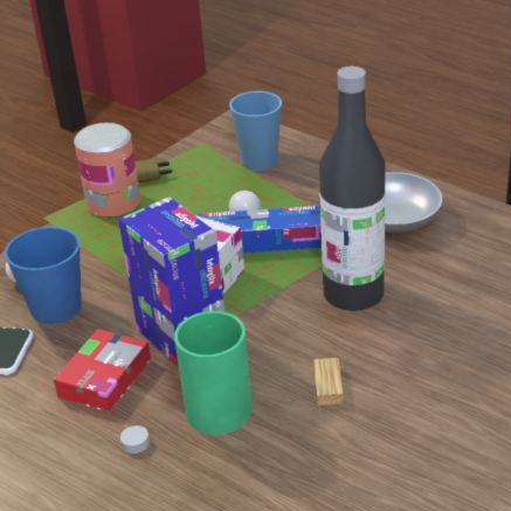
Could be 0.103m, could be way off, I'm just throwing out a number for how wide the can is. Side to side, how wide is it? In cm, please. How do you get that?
Depth ≈ 142.9 cm
Edges: (81, 175), (134, 165)
Apparent size = √((134 − 81)² + (175 − 165)²) = 54 px
Focal length ≈ 1070 px
Physical size = depth × apparent size ÷ focal length = 142.9 × 54 ÷ 1070 = 7.2 cm
